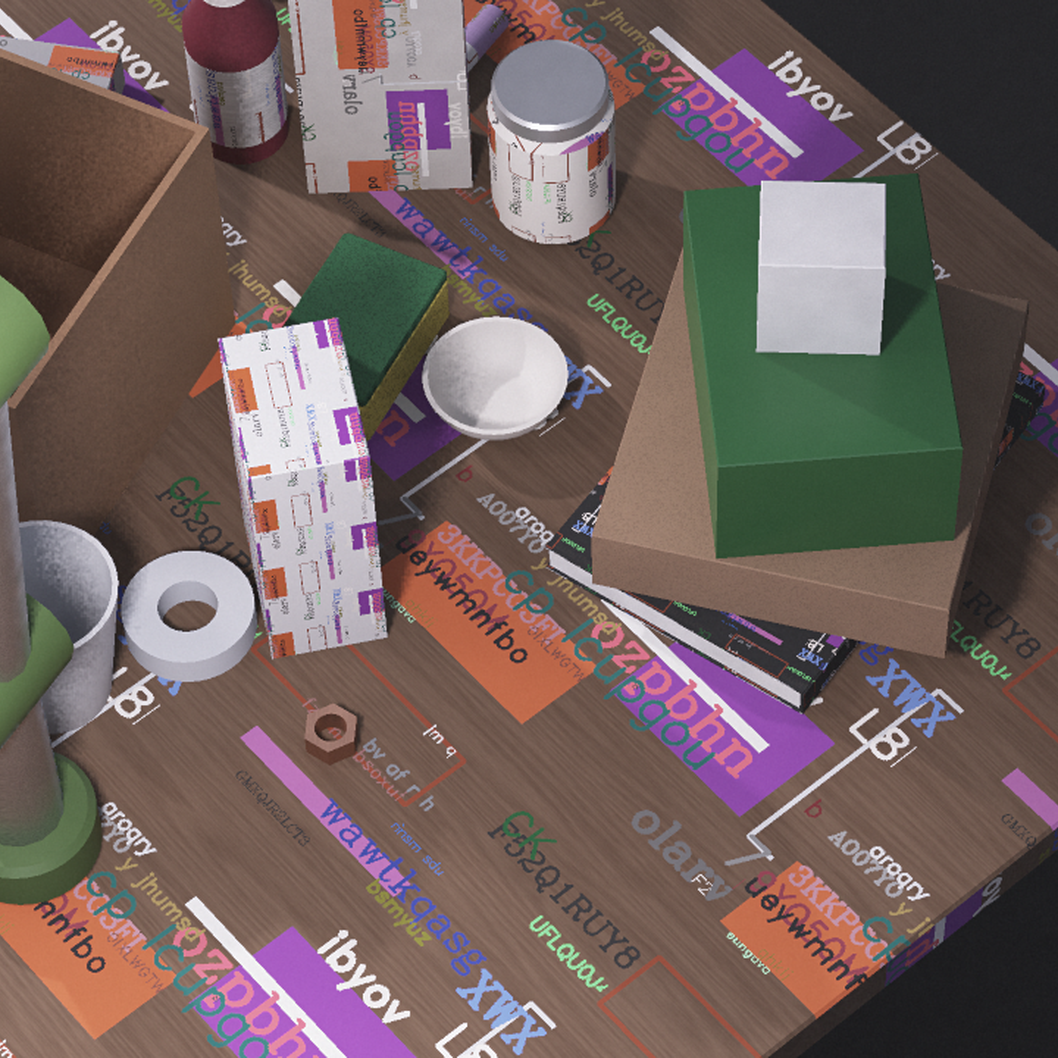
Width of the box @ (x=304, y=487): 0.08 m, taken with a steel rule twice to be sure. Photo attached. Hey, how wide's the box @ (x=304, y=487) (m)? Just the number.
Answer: 0.08
